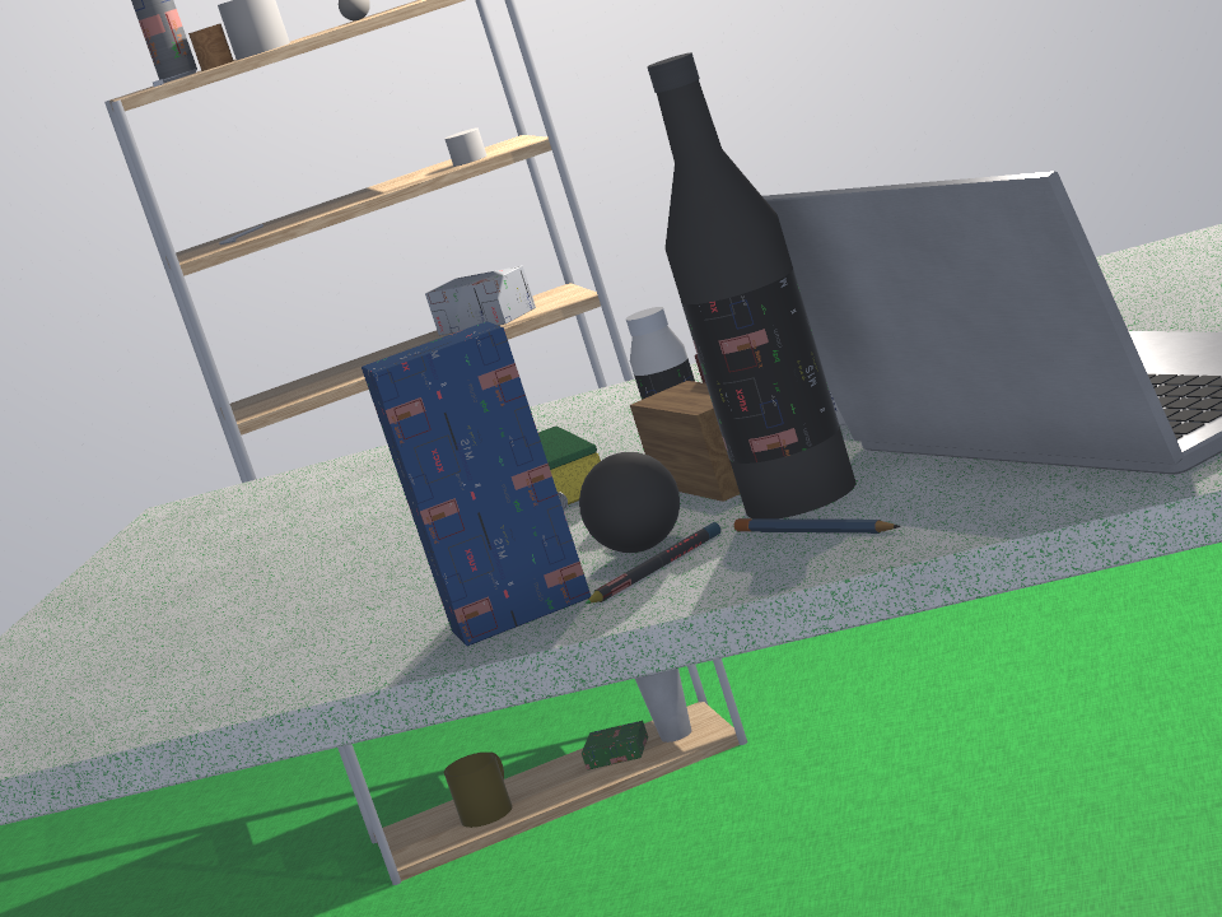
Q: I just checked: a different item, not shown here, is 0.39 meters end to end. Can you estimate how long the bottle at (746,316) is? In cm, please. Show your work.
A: Distance from the camera ≈ 145.4 cm
Edges: (669, 59), (805, 513)
Apparent span = √((805 − 669)² + (513 − 59)²) = 474 px
Focal length ≈ 2280 px
Actual span = distance from the camera × apparent span / focal length = 145.4 × 474 / 2280 = 30.2 cm
